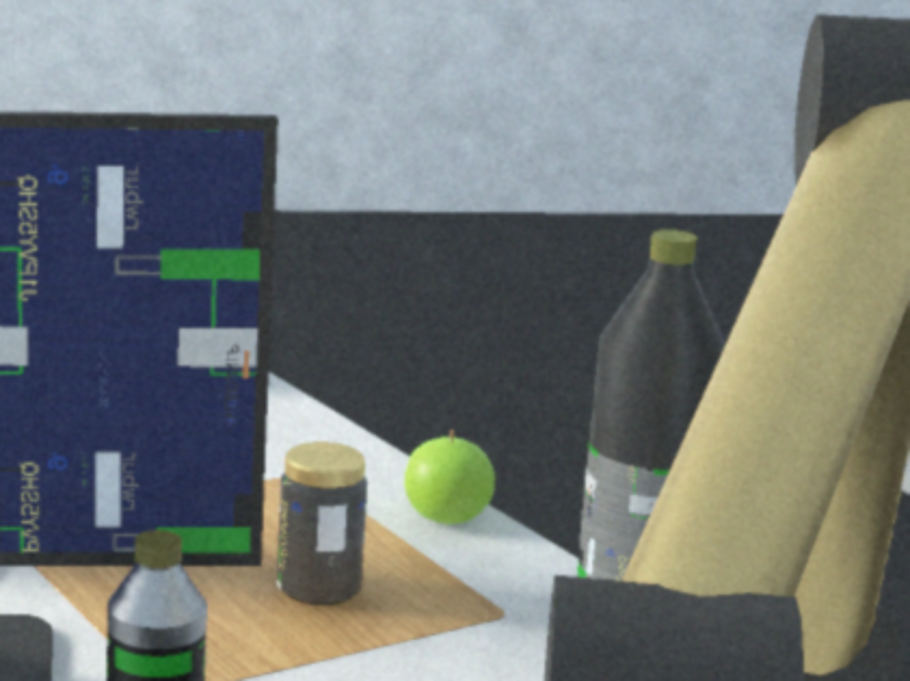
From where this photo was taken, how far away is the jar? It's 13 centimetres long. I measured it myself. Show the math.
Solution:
Real size = 13.0 cm, as given
Opposite edges: (319, 604), (325, 442)
Apparent size = sqrt((325 - 319)^2 + (604 - 442)^2) = 162 px
Focal length: about 2000 px
Depth = focal length * real size / apparent size = 2000 * 13.0 / 162 = 160.5 cm
